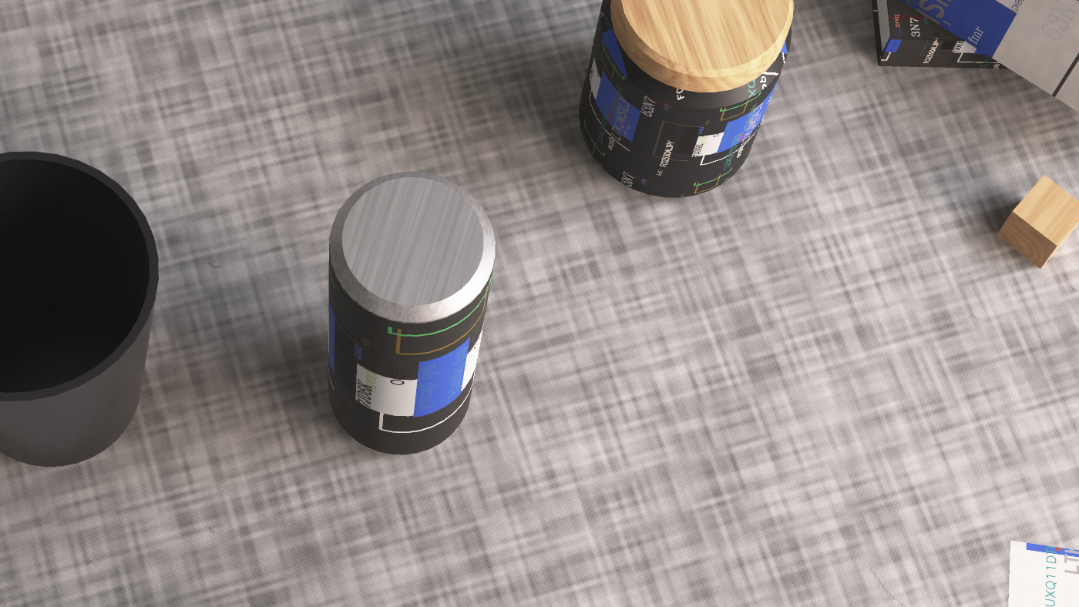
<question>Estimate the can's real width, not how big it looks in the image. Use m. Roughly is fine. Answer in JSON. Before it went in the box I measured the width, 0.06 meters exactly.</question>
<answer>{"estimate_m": 0.06}</answer>
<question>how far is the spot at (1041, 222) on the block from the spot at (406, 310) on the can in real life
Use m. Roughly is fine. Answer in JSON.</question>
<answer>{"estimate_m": 0.33}</answer>
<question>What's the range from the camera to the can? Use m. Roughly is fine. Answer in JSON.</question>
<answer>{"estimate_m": 0.79}</answer>
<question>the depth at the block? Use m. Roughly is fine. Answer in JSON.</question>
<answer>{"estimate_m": 0.97}</answer>
